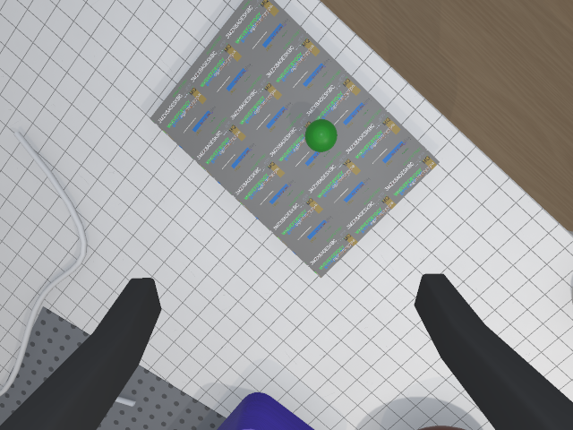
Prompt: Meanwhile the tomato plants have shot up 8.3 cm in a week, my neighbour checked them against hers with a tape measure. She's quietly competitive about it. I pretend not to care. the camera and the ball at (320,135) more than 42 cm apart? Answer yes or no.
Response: no

